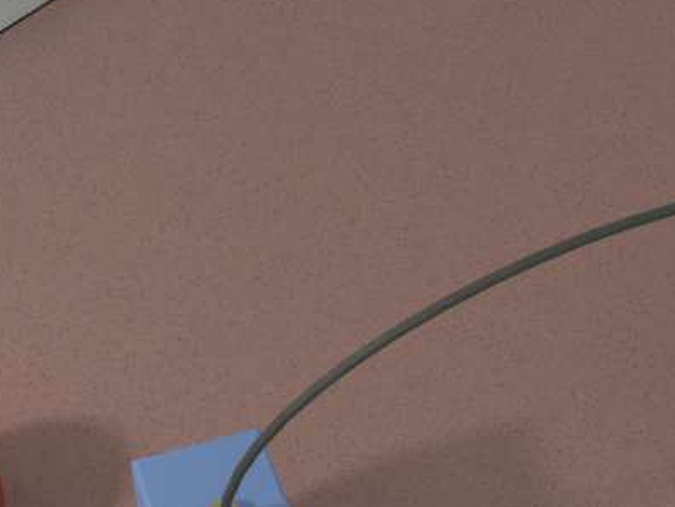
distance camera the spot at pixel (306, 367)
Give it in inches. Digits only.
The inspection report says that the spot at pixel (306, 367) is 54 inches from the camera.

54

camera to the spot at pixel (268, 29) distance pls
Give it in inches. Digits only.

62.2

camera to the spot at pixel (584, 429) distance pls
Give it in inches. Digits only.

52.6

